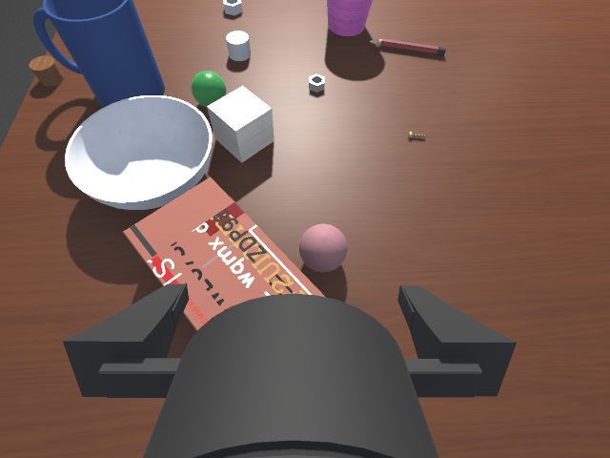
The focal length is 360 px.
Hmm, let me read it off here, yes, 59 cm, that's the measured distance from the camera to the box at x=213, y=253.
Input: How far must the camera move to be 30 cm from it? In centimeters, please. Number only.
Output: 29
